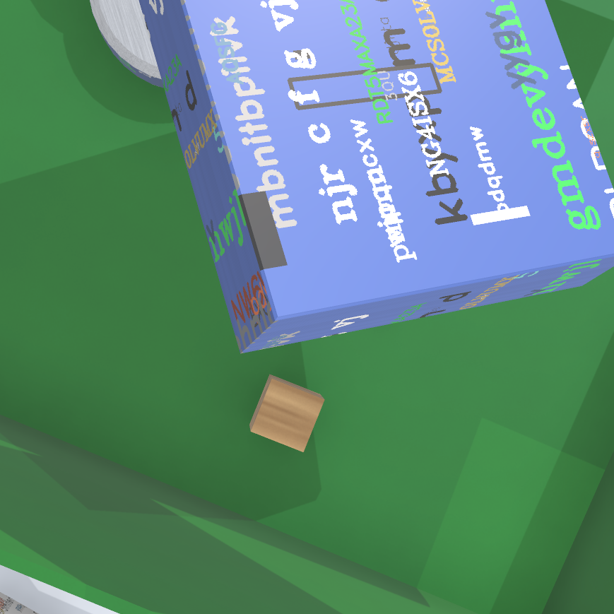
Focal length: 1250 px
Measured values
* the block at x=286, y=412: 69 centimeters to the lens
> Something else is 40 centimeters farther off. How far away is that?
109 centimeters
